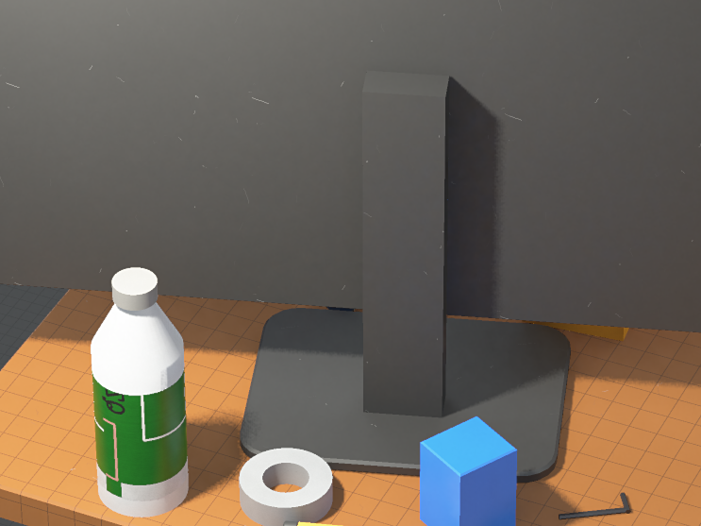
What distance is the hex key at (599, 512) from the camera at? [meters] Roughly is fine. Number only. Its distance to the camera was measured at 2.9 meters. 2.9
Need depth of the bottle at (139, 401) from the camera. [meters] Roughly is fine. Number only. 2.8
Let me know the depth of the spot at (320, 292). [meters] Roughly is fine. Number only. 3
